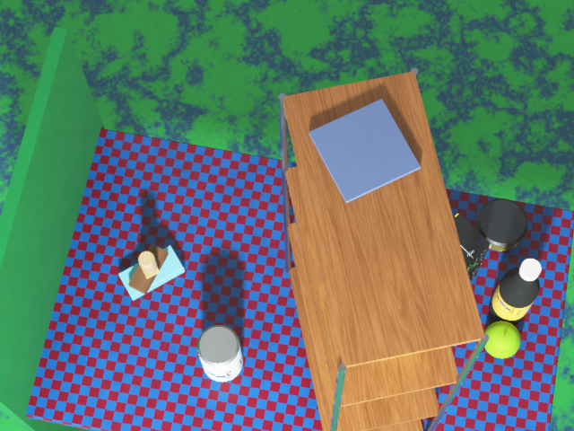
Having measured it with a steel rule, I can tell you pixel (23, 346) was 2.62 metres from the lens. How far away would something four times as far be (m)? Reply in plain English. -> It works out to 10.48 metres.
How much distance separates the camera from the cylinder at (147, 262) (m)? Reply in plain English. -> That's 2.71 metres.
